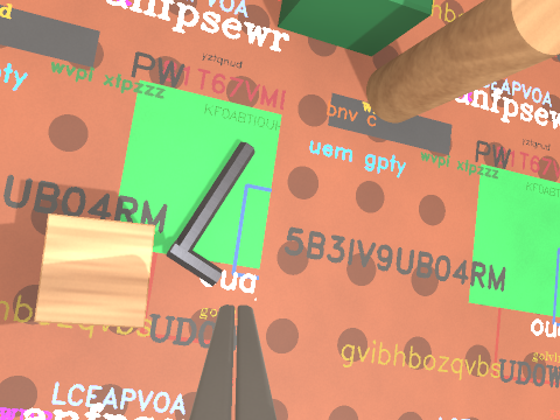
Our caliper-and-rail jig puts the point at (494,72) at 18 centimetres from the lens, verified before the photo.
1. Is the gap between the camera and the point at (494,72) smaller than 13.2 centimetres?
No
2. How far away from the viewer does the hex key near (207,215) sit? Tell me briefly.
20.1 centimetres.
